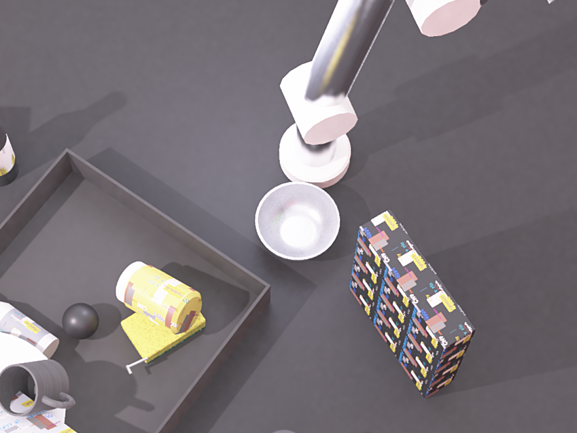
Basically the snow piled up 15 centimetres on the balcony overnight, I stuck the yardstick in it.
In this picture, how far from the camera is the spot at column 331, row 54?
The spot at column 331, row 54 is at a depth of 194 centimetres.
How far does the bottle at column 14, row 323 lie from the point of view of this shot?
In camera coordinates, the bottle at column 14, row 323 has a depth of 210 centimetres.
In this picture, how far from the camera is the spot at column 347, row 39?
Measured from the camera, the spot at column 347, row 39 is 189 centimetres away.
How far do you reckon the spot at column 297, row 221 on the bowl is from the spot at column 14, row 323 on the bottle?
A string stretched from the spot at column 297, row 221 on the bowl to the spot at column 14, row 323 on the bottle would measure 48 centimetres.
